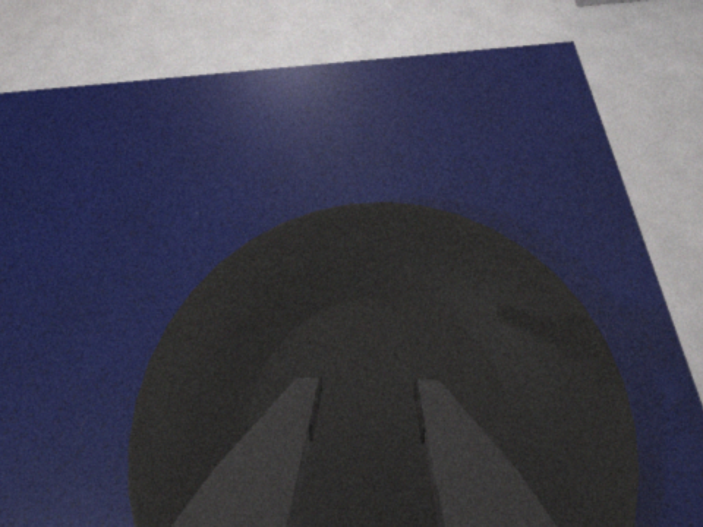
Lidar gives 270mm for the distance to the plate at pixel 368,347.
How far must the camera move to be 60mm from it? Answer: 210mm
